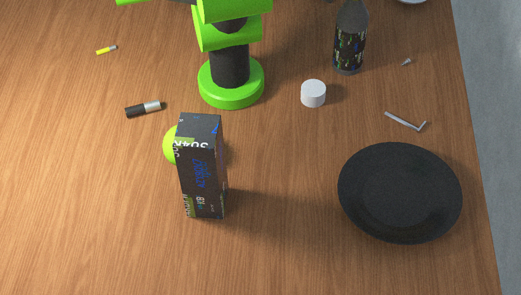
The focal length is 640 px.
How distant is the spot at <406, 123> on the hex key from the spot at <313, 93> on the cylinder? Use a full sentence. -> The straight-line distance between the spot at <313, 93> on the cylinder and the spot at <406, 123> on the hex key is 0.19 metres.
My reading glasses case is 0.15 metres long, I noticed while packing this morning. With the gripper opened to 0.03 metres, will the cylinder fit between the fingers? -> No.
